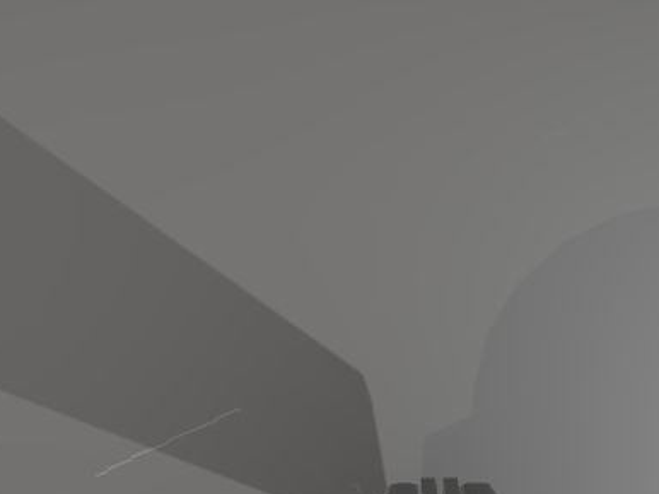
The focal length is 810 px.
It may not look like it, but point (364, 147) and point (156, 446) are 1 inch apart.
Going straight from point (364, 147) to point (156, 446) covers 1 inch.
